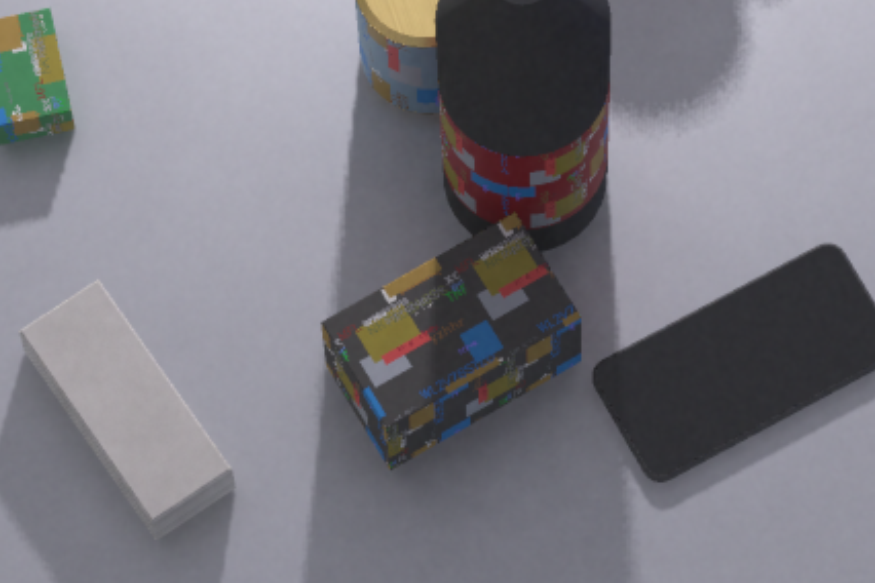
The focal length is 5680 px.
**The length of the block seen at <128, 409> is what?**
13 centimetres.

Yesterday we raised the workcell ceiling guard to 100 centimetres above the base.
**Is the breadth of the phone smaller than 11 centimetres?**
Yes.

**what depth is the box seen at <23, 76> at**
303 centimetres.

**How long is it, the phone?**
15 centimetres.

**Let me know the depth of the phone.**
300 centimetres.

